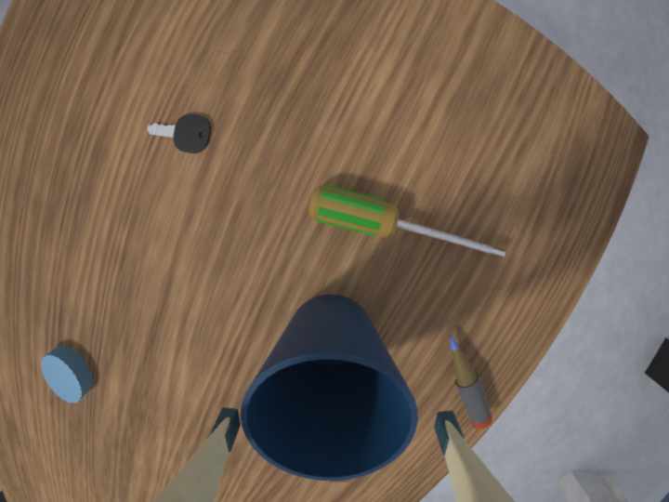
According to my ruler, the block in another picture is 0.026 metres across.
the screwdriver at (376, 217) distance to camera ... 0.192 metres.
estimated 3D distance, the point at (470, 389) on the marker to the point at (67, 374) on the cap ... 0.333 metres.
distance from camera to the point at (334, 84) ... 0.194 metres.
